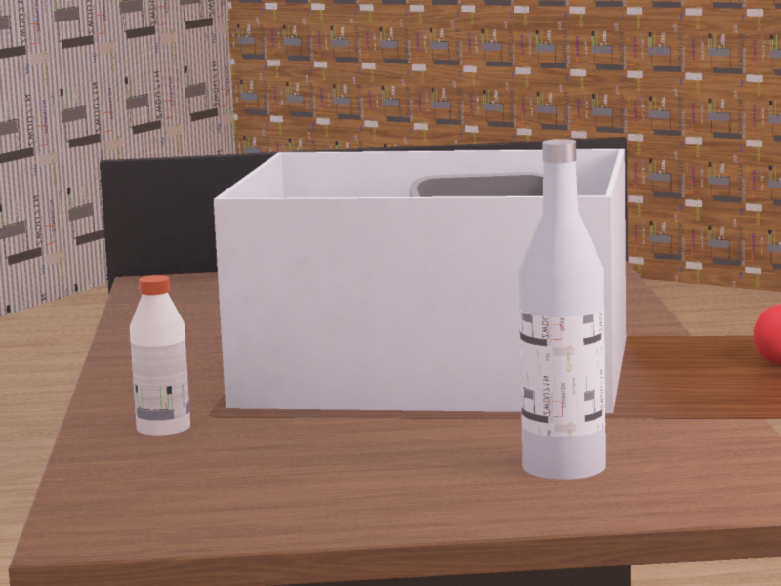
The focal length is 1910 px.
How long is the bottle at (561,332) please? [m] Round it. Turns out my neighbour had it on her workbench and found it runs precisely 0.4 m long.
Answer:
0.4 m.
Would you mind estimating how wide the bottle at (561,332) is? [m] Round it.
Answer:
About 0.1 m.
